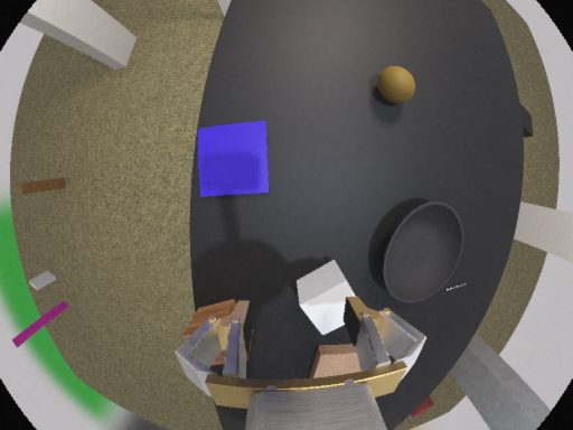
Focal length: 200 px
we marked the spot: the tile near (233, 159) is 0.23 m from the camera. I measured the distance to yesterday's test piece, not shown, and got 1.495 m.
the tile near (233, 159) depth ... 0.23 m
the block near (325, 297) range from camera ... 0.208 m
